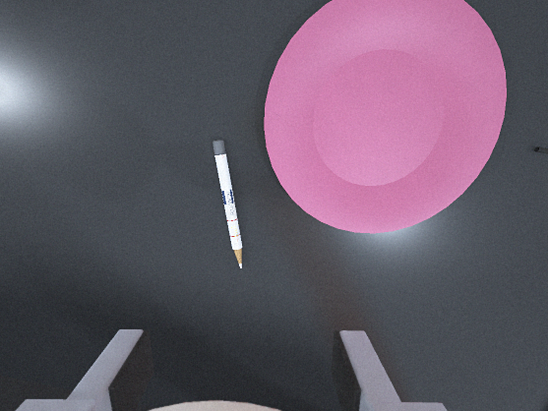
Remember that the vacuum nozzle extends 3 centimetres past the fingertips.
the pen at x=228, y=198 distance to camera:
25.5 centimetres
